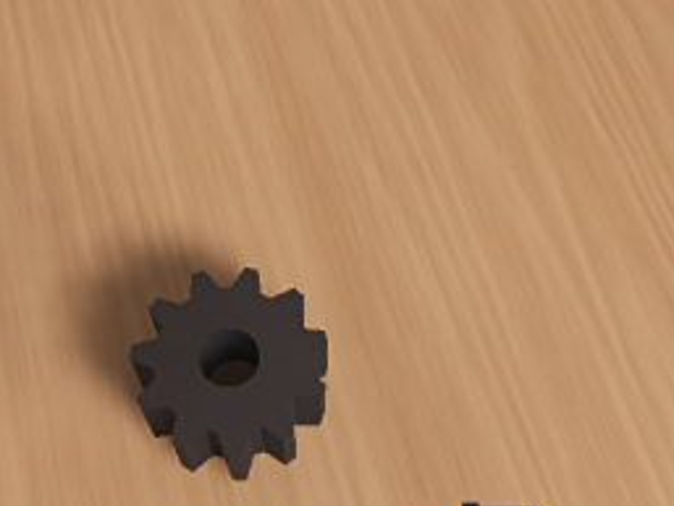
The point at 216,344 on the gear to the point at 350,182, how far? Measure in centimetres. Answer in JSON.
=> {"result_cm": 4.7}
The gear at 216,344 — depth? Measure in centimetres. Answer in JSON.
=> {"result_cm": 19.3}
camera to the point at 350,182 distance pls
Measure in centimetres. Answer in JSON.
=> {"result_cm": 21.9}
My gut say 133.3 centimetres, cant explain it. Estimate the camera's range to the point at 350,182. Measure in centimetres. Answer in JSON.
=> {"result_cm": 21.9}
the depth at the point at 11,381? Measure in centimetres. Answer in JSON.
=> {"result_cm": 20}
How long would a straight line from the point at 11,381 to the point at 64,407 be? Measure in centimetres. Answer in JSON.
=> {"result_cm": 1.1}
